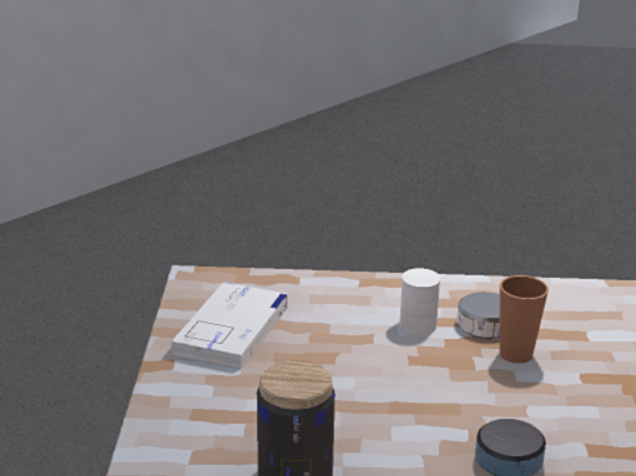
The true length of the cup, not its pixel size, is 0.12 meters.
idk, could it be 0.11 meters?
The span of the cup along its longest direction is 0.12 meters.
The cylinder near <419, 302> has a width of 0.05 meters.
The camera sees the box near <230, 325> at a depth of 1.63 meters.
